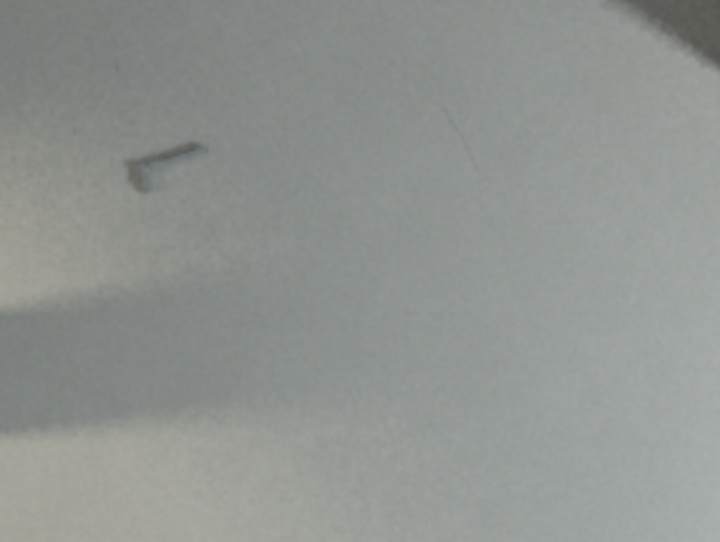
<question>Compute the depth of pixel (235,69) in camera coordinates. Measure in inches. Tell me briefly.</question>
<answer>Roughly 39.7 in.</answer>
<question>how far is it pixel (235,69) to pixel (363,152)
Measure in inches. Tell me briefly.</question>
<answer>Just about 3.2 in.</answer>
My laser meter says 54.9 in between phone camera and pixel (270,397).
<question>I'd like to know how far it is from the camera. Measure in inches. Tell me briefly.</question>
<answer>That's given as 54.9 in.</answer>
